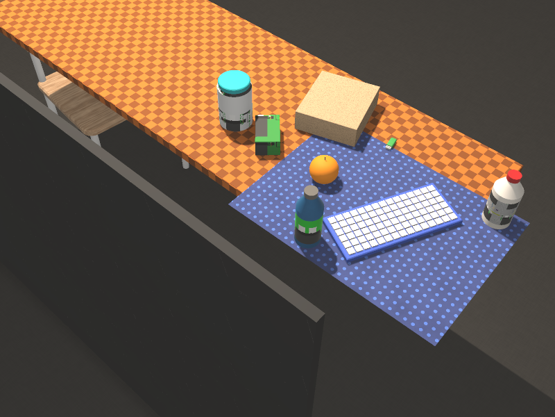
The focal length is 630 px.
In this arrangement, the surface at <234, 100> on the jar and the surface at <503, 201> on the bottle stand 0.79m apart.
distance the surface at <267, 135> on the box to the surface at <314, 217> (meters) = 0.39
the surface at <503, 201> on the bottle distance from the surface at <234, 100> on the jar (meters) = 0.79
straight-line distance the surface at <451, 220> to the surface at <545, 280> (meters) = 1.43
